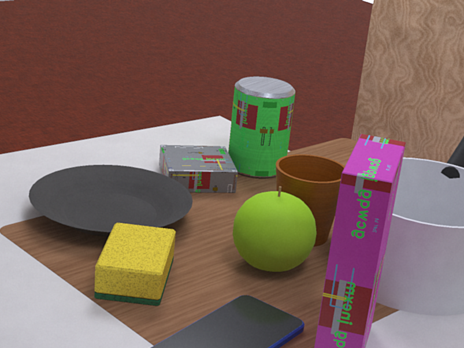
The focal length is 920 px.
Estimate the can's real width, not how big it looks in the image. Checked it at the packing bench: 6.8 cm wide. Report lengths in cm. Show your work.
Actual span = 6.8 cm (from the question)
There's nothing to calculate: the width is 6.8 cm.
